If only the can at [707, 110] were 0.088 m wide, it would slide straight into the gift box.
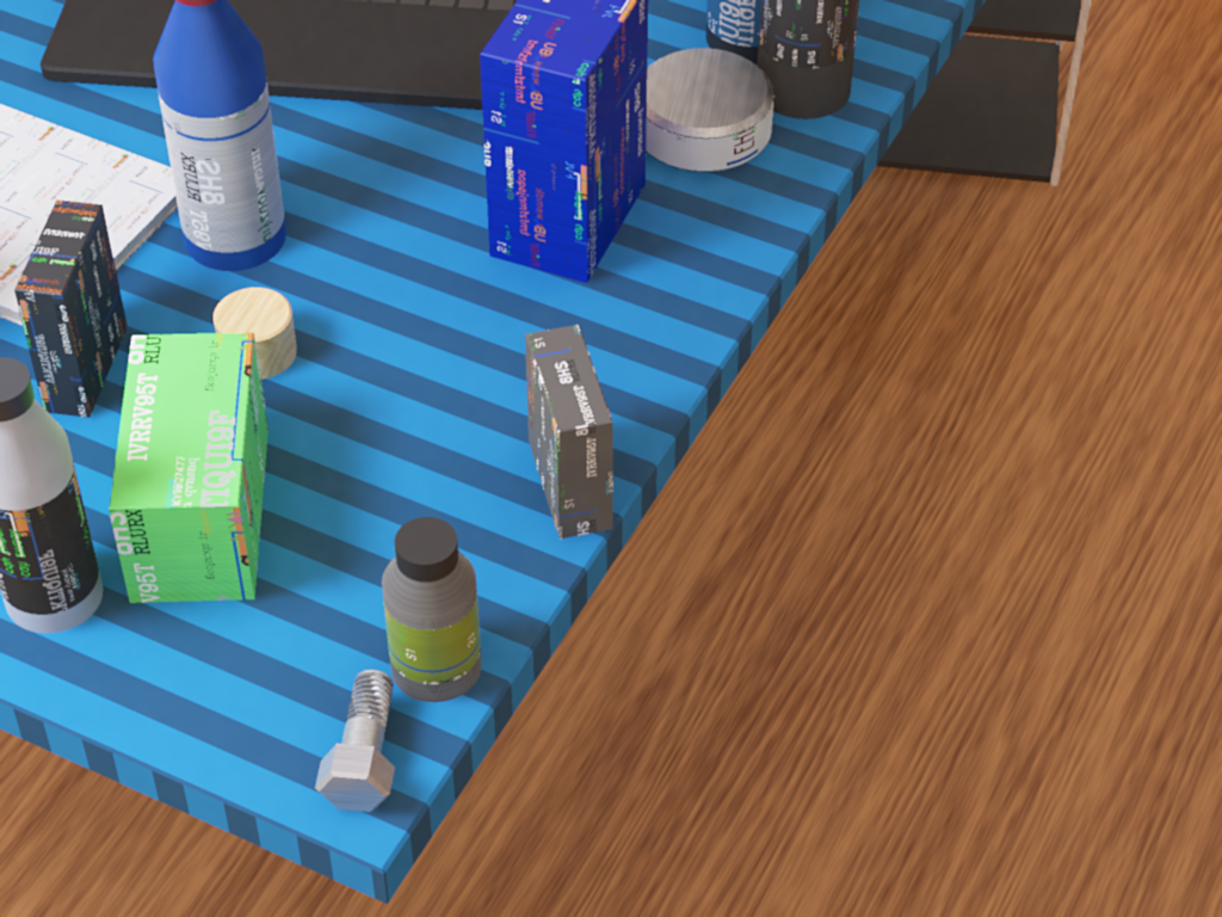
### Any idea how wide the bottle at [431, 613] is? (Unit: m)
0.044 m

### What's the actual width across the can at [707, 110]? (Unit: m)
0.076 m

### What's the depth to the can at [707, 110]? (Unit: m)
1.476 m

